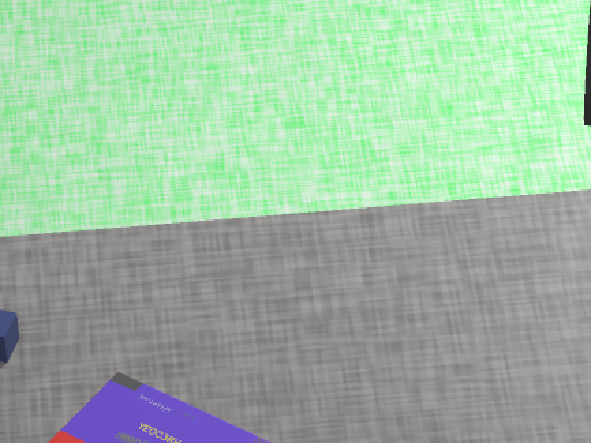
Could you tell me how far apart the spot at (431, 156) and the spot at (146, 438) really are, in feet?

4.3

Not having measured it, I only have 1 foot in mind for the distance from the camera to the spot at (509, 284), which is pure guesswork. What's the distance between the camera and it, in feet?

5.7

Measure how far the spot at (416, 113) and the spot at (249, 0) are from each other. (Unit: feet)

0.7

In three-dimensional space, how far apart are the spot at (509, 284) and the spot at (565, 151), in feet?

3.8

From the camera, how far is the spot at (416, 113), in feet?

9.5

